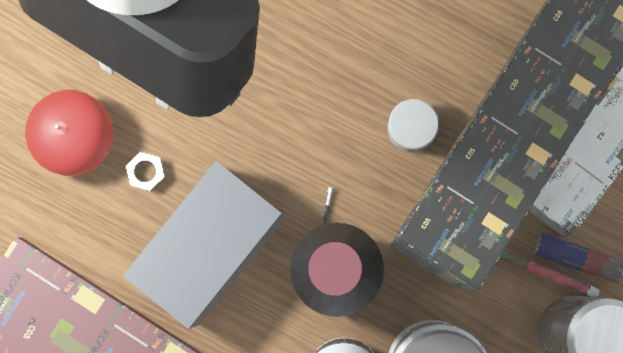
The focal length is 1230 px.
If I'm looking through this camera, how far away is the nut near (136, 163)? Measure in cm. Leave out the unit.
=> 92.1
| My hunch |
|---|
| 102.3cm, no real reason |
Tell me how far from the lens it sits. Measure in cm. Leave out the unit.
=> 92.1
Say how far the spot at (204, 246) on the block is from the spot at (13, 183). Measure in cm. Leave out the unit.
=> 17
